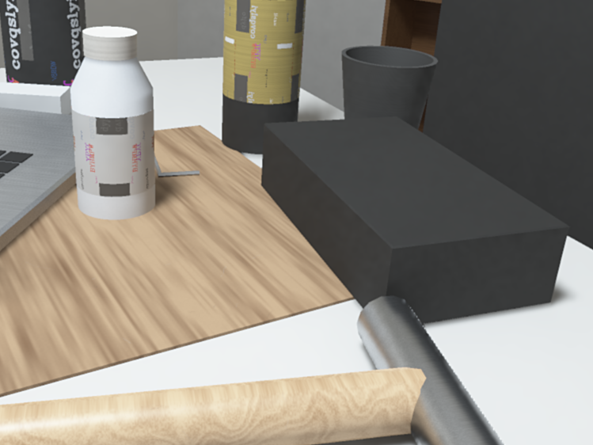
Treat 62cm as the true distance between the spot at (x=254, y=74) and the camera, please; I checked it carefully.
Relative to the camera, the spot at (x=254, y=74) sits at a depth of 62cm.
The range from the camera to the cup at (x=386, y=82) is 60cm.
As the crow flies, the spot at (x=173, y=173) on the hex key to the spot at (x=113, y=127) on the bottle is 11cm.
